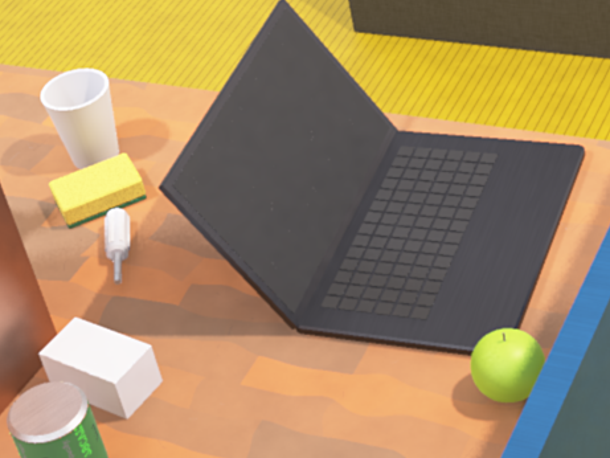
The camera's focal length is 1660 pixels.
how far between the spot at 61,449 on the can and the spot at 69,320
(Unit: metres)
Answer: Around 0.29 m, point to point.
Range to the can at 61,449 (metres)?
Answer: Around 1.46 m.
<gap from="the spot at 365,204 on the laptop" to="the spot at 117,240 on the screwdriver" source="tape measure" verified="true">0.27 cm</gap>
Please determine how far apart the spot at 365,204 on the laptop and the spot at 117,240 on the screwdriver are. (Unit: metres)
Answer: That 0.27 cm doesn't fit this picture. I'd estimate 0.27 m.
